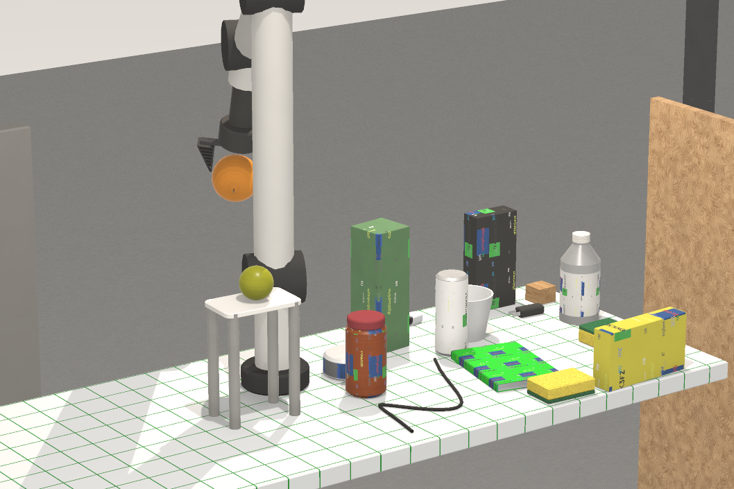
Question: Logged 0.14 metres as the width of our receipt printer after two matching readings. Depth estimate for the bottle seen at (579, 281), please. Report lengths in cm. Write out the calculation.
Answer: Physical size ≈ 16.0 cm
Endpoints: (579, 325), (581, 231)
Size in pixels = sqrt((581 - 579)^2 + (325 - 231)^2) = 94 px
Focal length ≈ 2630 px
Distance from the camera = focal length * physical size / size in pixels = 2630 * 16.0 / 94 = 447.7 cm
